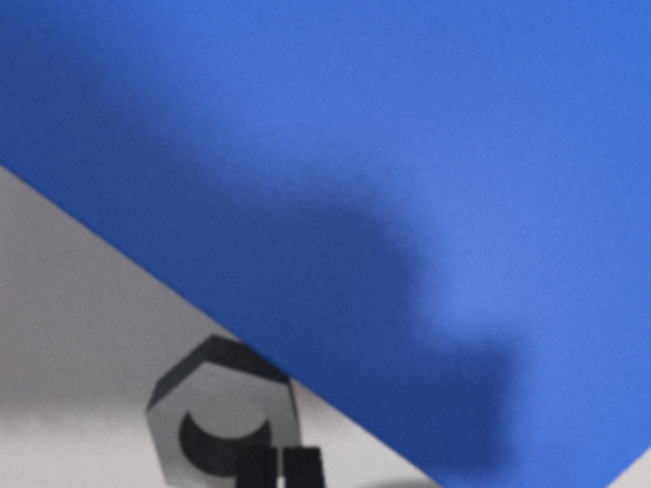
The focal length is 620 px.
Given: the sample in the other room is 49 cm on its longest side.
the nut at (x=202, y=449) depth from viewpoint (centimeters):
11.5
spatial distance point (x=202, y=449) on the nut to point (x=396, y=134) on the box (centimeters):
6.9
